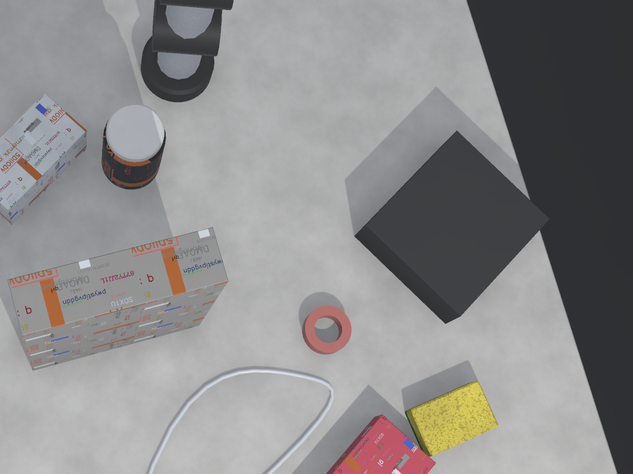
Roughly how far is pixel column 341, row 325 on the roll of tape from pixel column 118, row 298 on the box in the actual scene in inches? 14.8 inches.
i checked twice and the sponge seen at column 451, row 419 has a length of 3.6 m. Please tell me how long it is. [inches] 3.6 m can't be right. It looks like about 3.6 inches.
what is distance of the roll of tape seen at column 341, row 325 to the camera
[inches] 56.4 inches.
